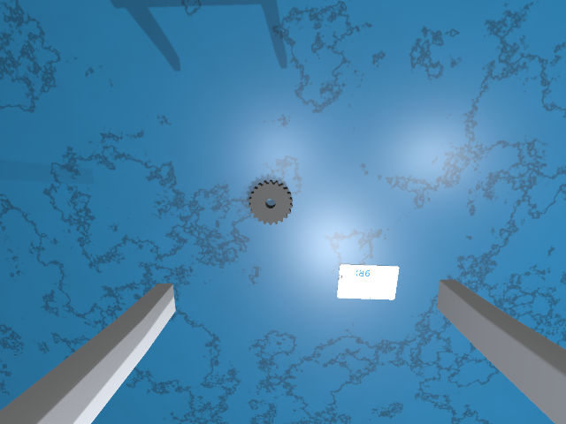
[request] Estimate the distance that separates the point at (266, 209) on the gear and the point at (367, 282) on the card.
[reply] 185 mm
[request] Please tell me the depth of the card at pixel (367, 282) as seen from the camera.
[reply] That's 431 mm.
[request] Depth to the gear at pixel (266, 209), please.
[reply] Its depth is about 387 mm.
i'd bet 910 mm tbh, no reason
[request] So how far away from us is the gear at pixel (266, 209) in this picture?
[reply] Roughly 387 mm from the viewpoint.
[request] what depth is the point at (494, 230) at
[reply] It's about 412 mm away.
